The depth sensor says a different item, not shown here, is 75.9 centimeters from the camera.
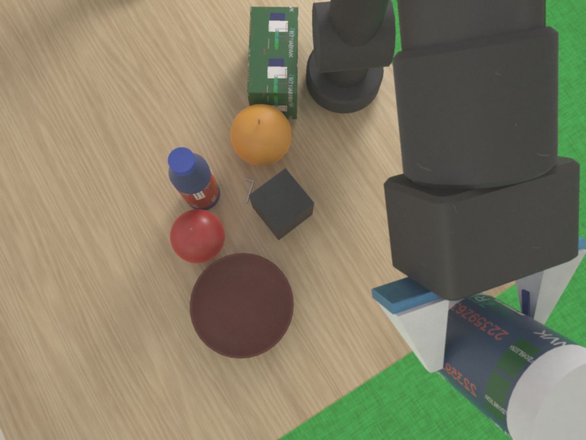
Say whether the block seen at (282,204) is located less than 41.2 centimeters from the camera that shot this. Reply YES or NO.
NO.
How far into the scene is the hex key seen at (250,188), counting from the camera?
Looks like 66.5 centimeters.
